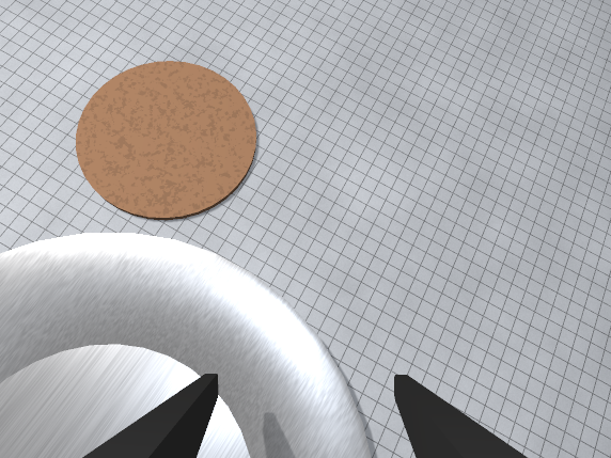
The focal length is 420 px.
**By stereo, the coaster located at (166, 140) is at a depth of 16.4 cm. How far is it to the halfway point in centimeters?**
8.2cm

